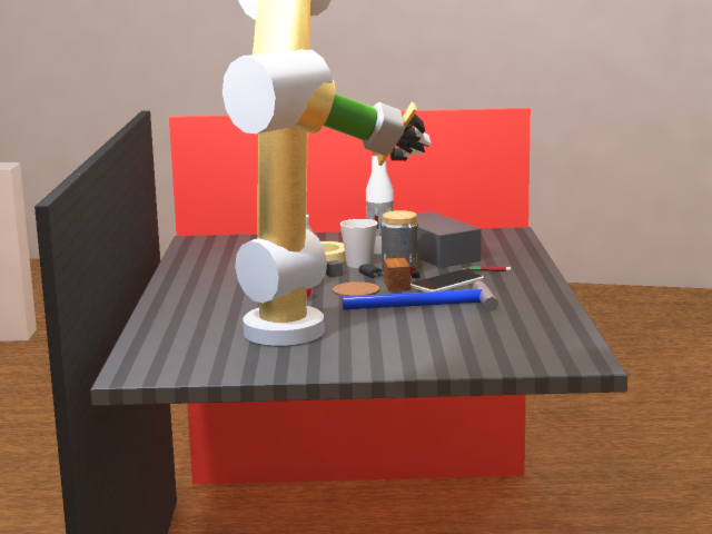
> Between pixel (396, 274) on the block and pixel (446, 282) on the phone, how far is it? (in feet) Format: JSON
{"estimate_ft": 0.4}
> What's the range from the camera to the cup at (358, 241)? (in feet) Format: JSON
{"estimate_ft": 8.2}
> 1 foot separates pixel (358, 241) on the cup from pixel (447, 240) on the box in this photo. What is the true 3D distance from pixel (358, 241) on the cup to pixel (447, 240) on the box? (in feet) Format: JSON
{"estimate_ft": 1}
